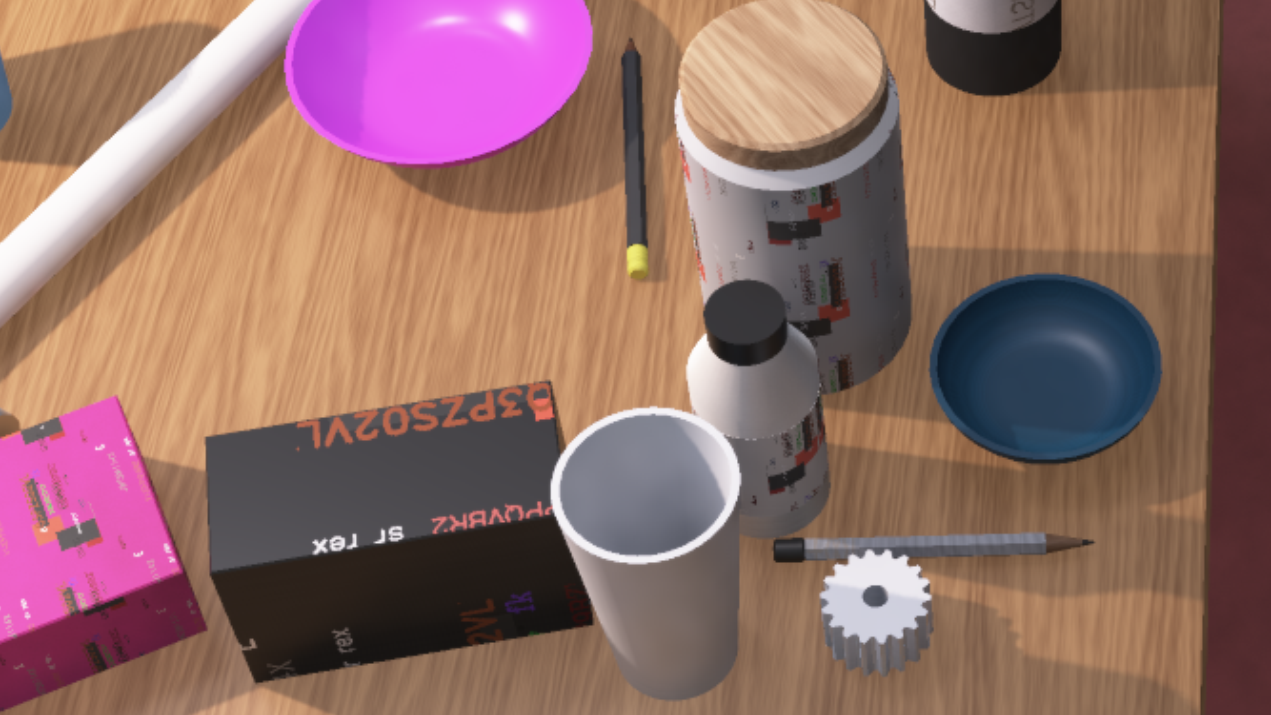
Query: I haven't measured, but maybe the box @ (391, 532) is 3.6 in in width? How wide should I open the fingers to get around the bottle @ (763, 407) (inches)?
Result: 1.8 in
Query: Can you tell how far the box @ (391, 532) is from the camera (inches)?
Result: 41.5 in
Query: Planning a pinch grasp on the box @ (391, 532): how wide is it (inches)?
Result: 4.8 in
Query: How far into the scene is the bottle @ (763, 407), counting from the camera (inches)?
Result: 42.5 in
